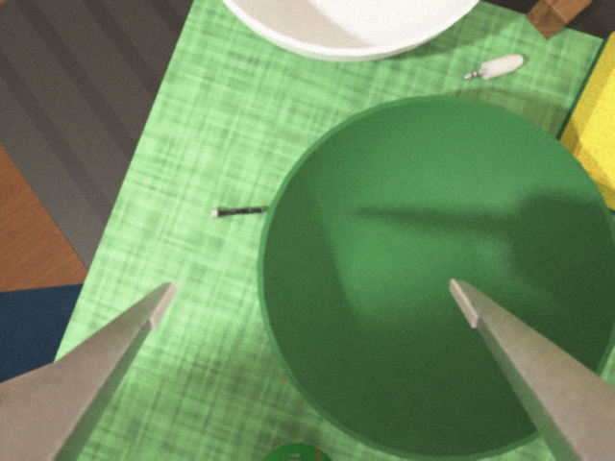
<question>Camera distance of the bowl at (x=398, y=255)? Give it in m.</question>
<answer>About 0.237 m.</answer>
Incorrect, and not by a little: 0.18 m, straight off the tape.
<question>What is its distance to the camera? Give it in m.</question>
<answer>The camera is 0.18 m from the bowl at (x=398, y=255).</answer>
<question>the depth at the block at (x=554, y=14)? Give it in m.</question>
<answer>0.177 m.</answer>
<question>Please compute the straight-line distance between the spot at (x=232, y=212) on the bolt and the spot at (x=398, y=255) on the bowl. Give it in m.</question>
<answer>Straight line: 0.081 m.</answer>
